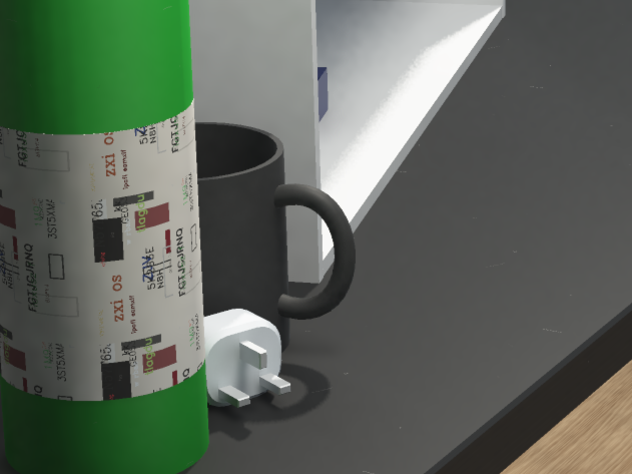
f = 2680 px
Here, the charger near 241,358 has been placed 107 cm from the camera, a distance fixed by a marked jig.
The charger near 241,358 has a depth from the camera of 107 cm.
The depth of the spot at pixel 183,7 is 97.4 cm.
